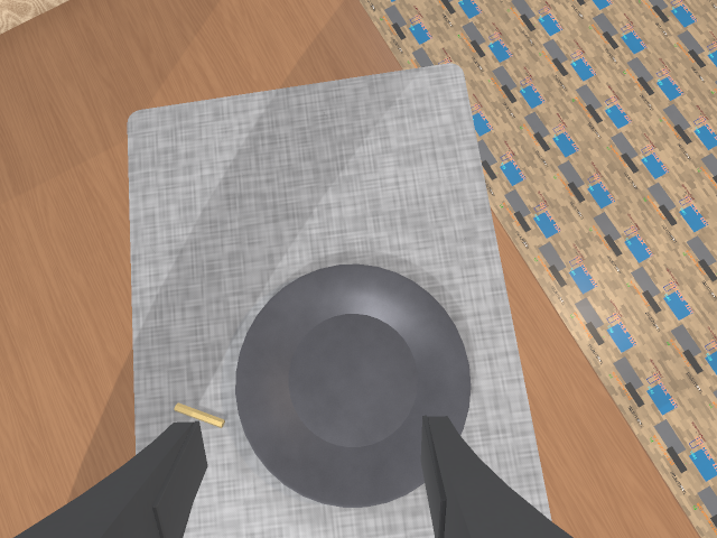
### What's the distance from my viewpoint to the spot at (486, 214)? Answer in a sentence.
The distance from the camera to the spot at (486, 214) is 0.419 m.

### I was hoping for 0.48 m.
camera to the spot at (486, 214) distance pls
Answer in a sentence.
In camera coordinates, the spot at (486, 214) has a depth of 0.419 m.

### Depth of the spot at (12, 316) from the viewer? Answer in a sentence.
The camera sees the spot at (12, 316) at a depth of 0.427 m.

